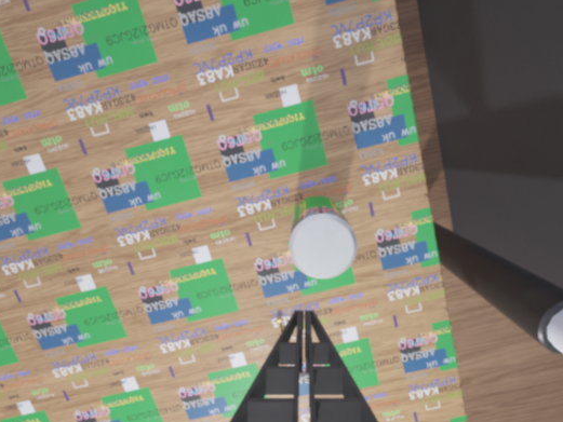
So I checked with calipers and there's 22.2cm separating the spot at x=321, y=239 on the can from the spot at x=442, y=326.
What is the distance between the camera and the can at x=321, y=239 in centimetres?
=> 19.2
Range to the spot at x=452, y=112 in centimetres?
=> 63
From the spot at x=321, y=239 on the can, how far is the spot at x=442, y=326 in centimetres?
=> 22.2
